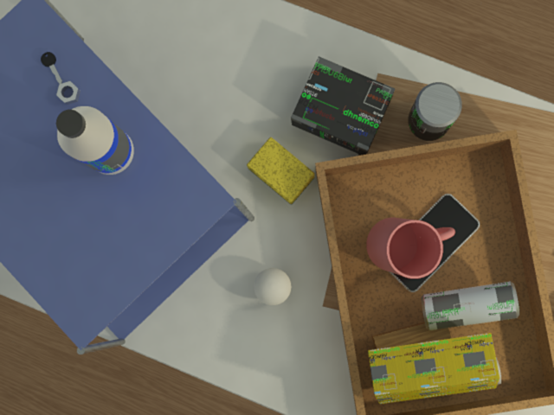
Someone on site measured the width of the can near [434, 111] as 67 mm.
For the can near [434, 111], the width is 67 mm.
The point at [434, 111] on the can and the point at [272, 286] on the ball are 373 mm apart.
